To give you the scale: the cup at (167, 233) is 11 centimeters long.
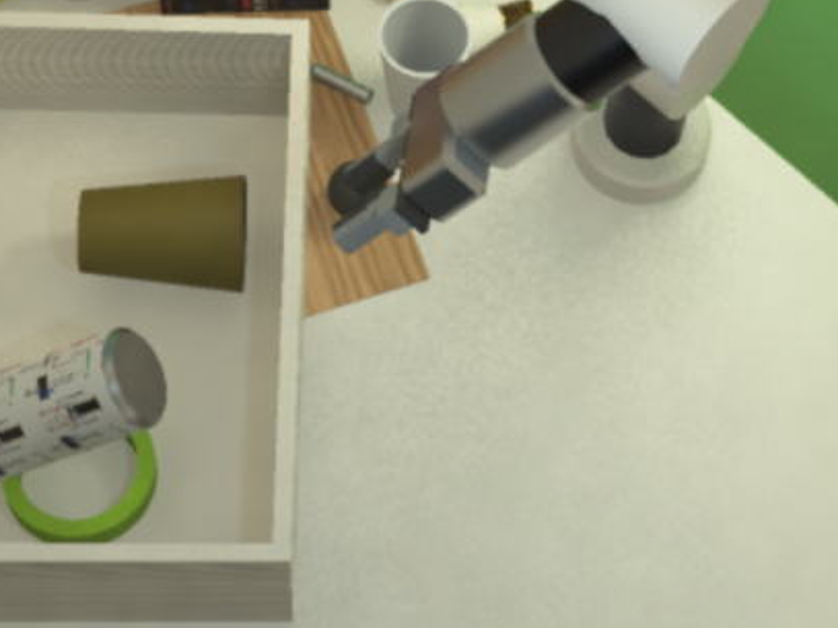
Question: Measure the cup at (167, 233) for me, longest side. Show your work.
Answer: Actual size = 11.0 cm (from the question)
There's nothing to calculate: the length is 11.0 cm.
